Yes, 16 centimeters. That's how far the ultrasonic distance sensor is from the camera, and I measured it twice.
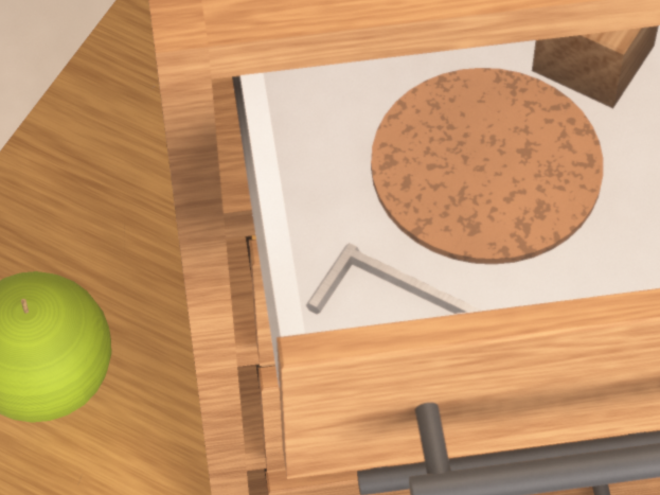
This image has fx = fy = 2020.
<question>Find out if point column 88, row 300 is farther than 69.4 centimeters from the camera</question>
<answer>Yes</answer>
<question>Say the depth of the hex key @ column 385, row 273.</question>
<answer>I'd say 73.4 centimeters.</answer>
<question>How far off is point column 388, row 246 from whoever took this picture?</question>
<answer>The camera is 74.6 centimeters from point column 388, row 246.</answer>
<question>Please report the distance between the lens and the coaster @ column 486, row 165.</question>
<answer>Depth: 76 centimeters.</answer>
